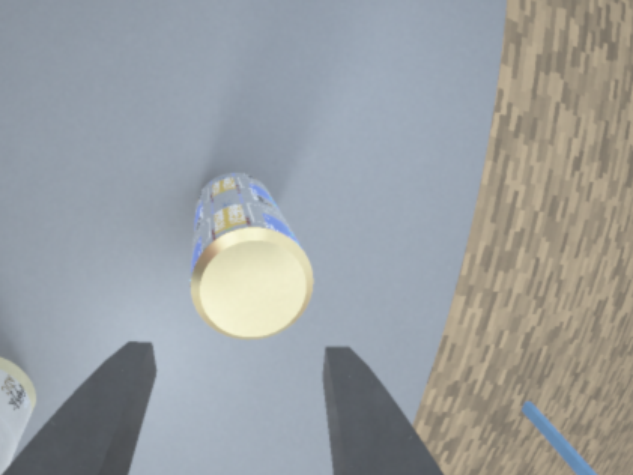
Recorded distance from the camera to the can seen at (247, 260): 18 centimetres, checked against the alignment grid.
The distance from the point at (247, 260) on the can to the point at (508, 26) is 130.5 centimetres.
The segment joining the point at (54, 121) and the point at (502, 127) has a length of 125.6 centimetres.
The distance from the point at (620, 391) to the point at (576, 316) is 75.4 centimetres.
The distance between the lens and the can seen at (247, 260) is 18 centimetres.
